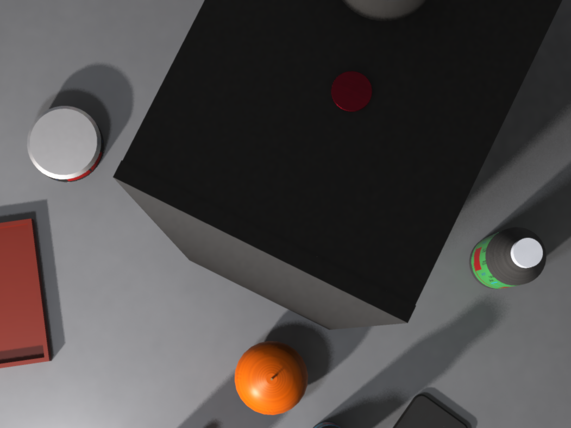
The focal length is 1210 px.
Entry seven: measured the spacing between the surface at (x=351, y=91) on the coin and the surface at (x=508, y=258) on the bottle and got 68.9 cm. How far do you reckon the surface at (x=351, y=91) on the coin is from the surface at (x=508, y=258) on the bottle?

68.9 cm

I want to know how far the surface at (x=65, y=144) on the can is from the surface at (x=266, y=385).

39.1 cm

